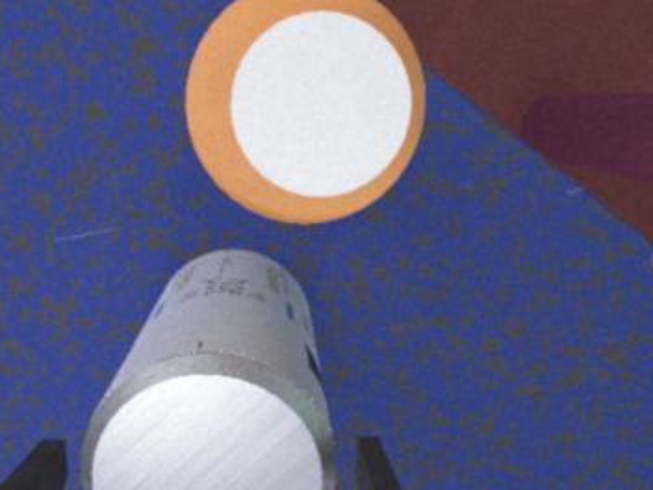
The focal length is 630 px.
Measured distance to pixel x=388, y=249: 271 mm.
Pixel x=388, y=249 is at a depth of 271 mm.
